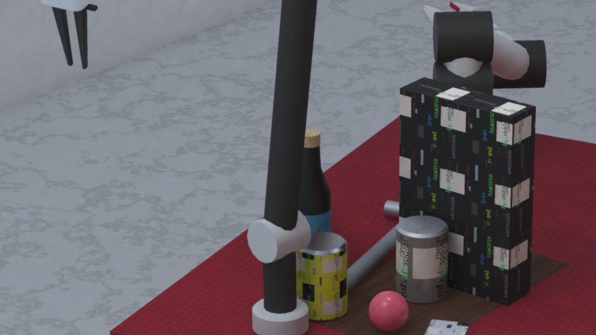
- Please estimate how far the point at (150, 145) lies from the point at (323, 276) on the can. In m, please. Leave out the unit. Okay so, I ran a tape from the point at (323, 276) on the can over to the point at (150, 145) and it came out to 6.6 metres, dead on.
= 6.6
